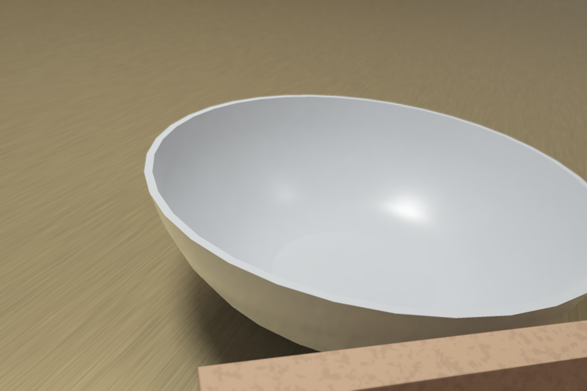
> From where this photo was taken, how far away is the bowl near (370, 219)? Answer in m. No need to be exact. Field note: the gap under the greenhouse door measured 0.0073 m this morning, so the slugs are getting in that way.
0.3 m
